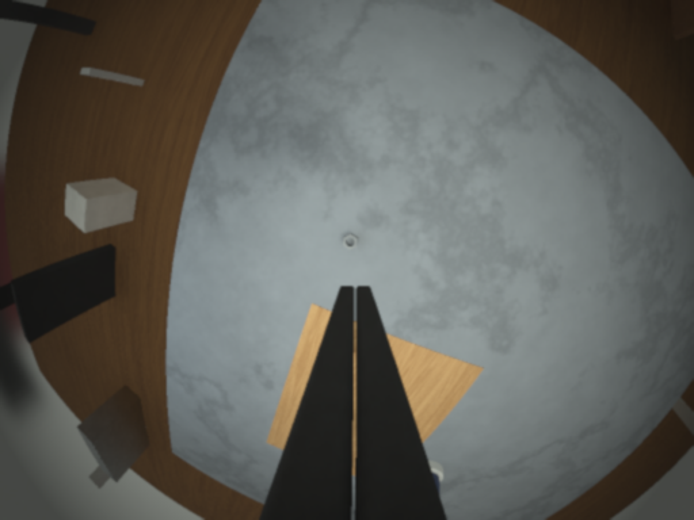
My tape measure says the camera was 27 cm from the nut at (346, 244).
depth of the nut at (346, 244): 27 cm
